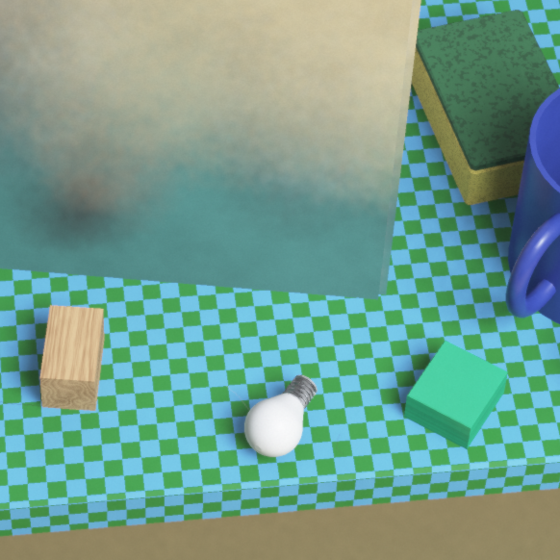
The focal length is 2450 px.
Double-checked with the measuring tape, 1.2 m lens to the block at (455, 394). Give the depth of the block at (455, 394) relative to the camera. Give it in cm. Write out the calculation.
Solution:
Distance from the camera ≈ 120.0 cm (given)
Answer: 120.0 cm
